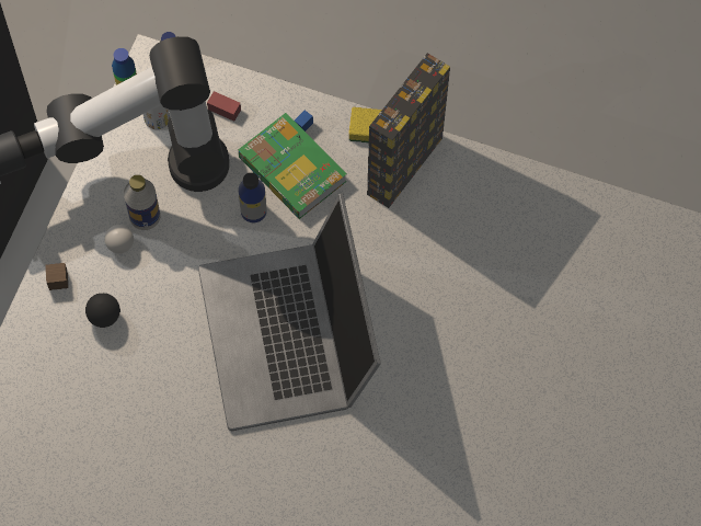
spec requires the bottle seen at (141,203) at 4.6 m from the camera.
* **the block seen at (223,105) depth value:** 3.73 m
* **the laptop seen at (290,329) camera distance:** 3.56 m
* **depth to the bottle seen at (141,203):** 3.55 m
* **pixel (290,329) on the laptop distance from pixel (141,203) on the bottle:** 0.37 m
